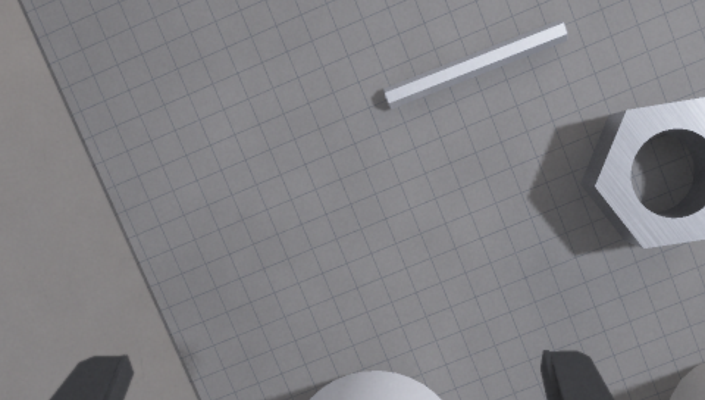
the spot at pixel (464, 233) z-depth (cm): 22
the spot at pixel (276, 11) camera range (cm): 22
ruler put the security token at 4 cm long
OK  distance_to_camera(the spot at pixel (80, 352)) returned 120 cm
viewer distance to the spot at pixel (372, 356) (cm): 24
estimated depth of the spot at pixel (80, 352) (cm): 120
